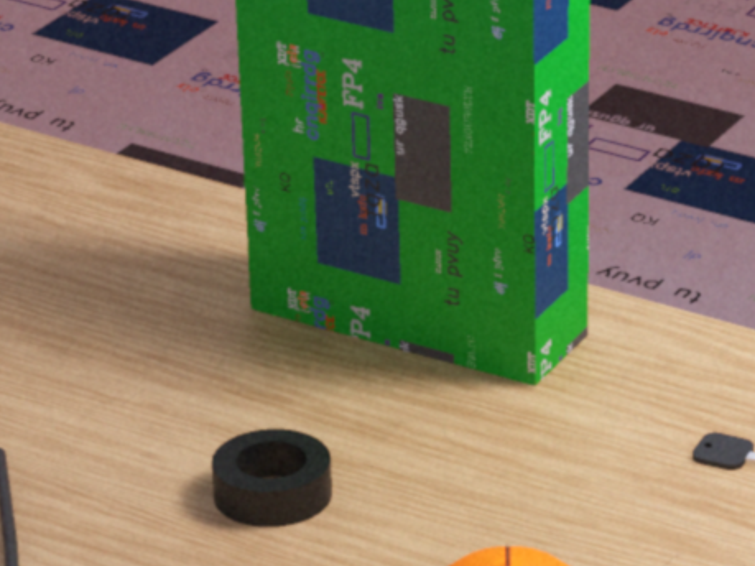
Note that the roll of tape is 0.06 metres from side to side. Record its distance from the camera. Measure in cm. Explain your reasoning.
Physical span ~ 6.0 cm, as given
Edge pixels: (213, 478), (331, 478)
Span in the image = 331 - 213 = 118 px
Focal length ~ 3690 px
Distance = focal length * physical span / span in the image = 3690 * 6.0 / 118 = 187.6 cm
